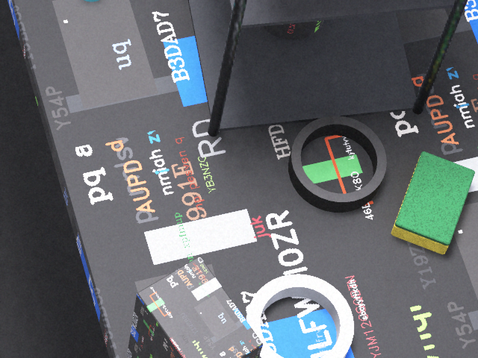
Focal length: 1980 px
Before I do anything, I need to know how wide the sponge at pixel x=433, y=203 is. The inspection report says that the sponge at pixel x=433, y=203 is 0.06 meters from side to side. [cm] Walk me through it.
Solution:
Actual span = 6.0 cm, as given
Answer: 6.0 cm
